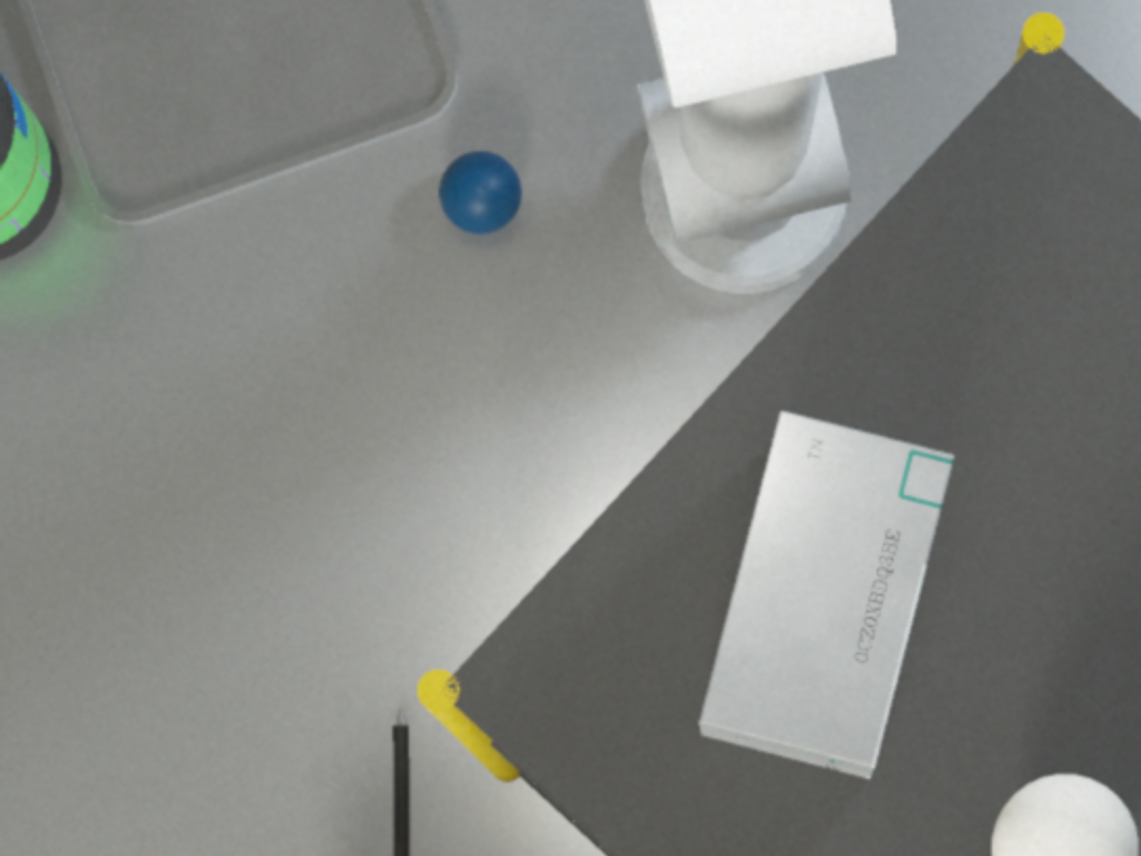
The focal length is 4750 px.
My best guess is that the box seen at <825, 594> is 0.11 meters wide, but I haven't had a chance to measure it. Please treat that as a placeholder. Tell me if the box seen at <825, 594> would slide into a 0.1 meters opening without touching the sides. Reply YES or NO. YES
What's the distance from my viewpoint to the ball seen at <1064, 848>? Approximately 1.82 meters
